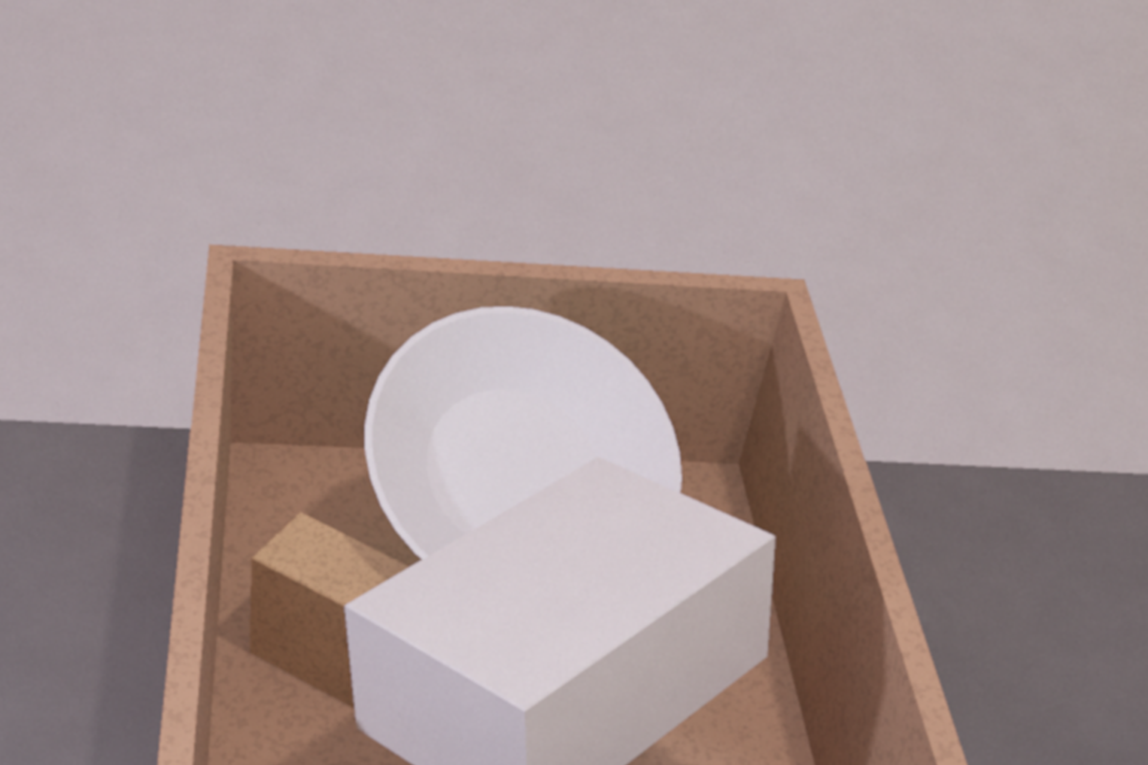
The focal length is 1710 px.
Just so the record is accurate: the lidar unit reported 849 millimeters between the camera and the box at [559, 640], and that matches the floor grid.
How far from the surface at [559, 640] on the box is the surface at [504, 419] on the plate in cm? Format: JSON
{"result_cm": 27}
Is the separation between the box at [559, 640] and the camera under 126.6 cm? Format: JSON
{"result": true}
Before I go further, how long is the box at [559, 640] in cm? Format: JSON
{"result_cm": 21.8}
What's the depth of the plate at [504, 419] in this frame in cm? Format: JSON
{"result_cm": 108.8}
